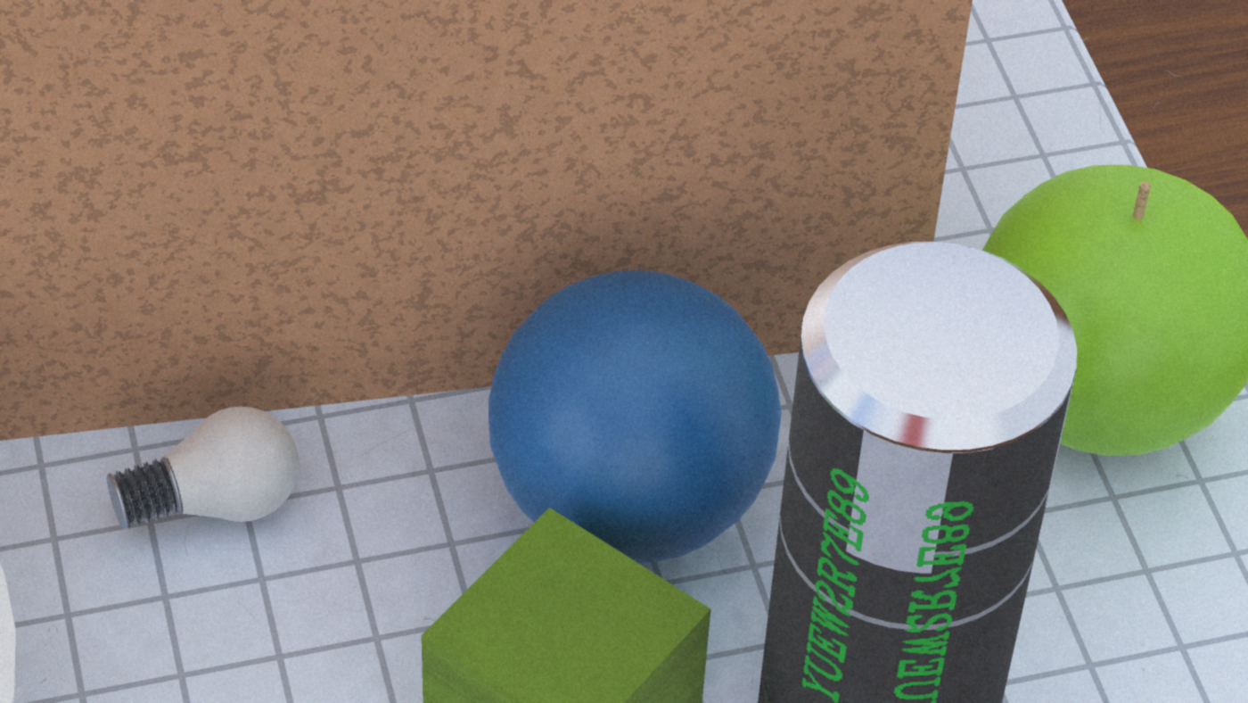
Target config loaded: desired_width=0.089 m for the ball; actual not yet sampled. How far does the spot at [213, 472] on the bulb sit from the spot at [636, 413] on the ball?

0.103 m

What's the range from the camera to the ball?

0.674 m

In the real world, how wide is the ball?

0.065 m

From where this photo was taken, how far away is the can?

0.586 m

